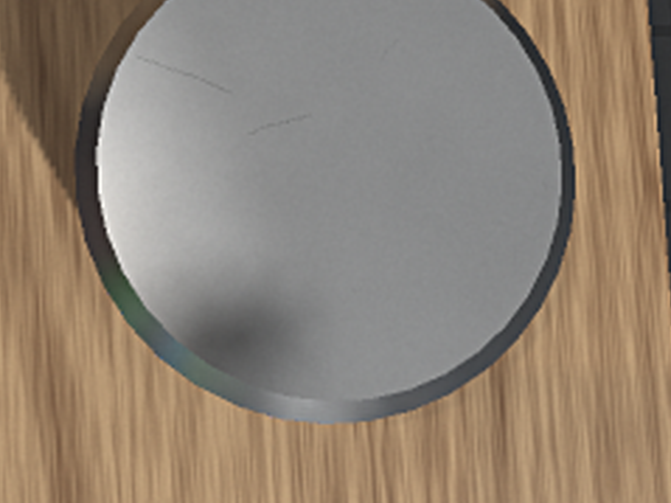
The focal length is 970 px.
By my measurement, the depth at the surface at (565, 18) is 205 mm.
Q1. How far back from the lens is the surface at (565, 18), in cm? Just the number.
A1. 20.5

